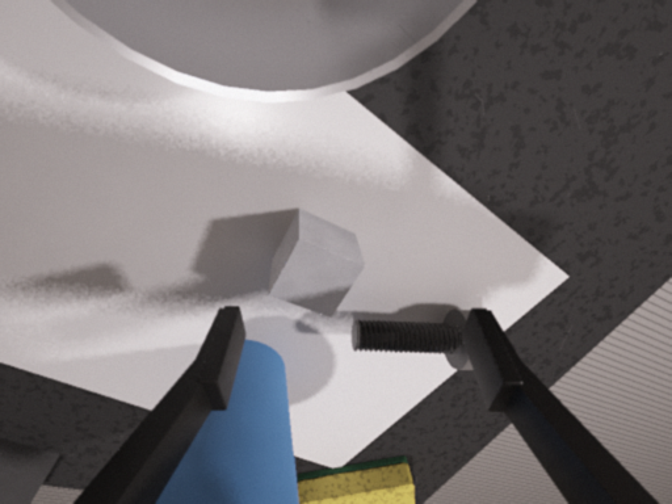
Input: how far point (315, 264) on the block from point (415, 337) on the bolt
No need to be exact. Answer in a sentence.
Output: Going straight from point (315, 264) on the block to point (415, 337) on the bolt covers 9 centimetres.
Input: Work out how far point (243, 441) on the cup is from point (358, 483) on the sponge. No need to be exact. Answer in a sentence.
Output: The 3D distance between point (243, 441) on the cup and point (358, 483) on the sponge comes to 19 centimetres.
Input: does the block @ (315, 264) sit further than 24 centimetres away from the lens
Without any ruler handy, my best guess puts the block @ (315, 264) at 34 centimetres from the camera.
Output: no
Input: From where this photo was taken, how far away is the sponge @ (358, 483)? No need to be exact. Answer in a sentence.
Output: The camera sees the sponge @ (358, 483) at a depth of 30 centimetres.
